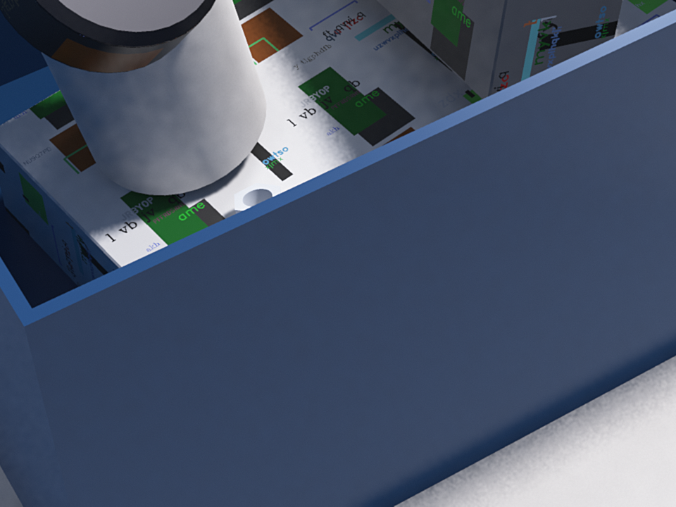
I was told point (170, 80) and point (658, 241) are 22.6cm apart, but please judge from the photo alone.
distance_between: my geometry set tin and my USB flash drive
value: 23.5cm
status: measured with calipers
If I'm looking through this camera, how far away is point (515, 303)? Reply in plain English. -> Point (515, 303) sits about 67.4cm away.
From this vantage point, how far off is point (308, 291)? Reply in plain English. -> I'd say 59.3cm.
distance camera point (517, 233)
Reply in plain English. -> Point (517, 233) sits about 63.9cm away.
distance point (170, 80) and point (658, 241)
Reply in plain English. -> The distance is about 19.8cm.
